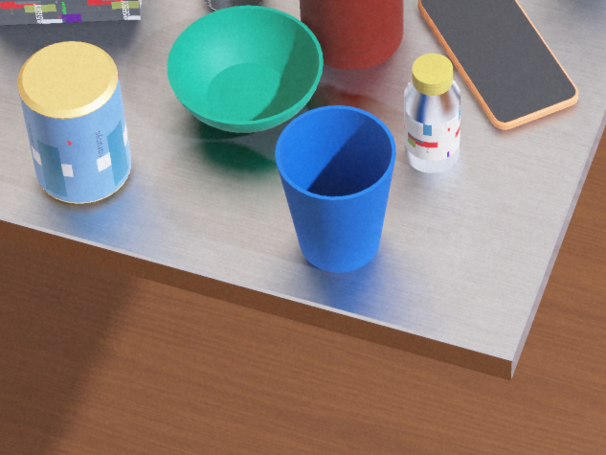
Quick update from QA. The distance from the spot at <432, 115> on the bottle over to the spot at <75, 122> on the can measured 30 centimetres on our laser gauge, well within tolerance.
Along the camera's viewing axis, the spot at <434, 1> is 218 centimetres out.
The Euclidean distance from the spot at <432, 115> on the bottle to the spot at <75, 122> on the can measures 30 centimetres.
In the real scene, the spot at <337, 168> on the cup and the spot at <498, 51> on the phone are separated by 22 centimetres, point to point.
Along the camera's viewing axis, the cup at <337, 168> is 201 centimetres out.
